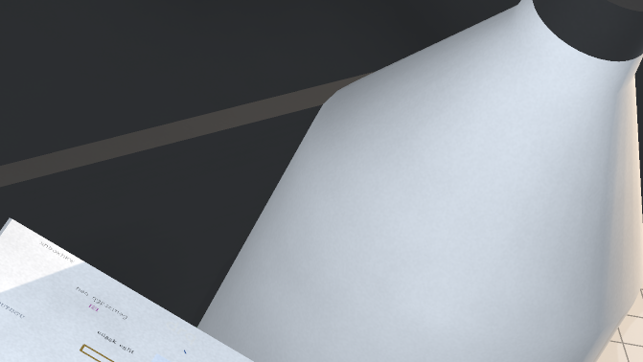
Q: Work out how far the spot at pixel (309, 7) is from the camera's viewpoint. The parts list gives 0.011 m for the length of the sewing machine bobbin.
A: roughly 1.628 m
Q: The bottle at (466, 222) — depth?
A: roughly 1.164 m
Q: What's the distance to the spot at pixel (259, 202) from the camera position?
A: roughly 1.416 m
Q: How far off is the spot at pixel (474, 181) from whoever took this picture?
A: roughly 1.163 m
